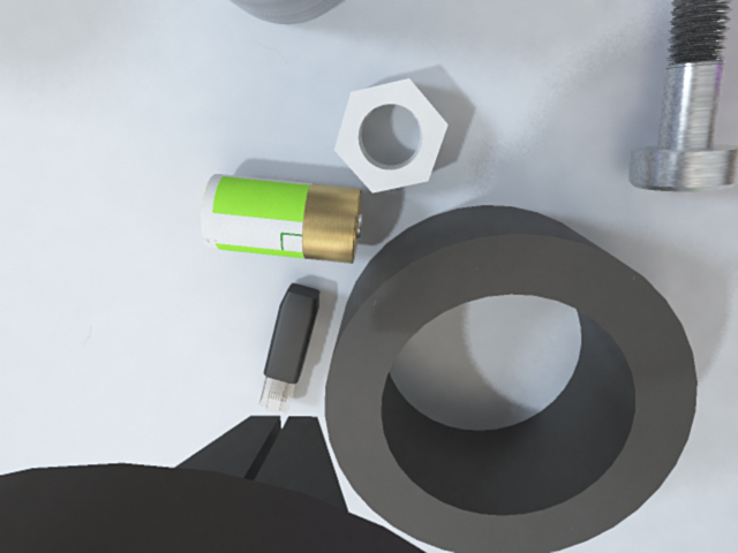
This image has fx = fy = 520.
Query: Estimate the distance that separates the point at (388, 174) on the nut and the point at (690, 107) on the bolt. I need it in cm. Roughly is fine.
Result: ~9 cm.
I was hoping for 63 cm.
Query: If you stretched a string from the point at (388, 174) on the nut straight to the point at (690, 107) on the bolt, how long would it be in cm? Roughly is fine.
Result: ~9 cm.
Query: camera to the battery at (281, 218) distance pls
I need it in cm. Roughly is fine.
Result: ~17 cm.
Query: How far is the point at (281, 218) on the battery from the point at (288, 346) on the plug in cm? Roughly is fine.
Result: ~5 cm.
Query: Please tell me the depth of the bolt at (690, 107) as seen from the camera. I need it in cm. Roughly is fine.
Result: ~15 cm.
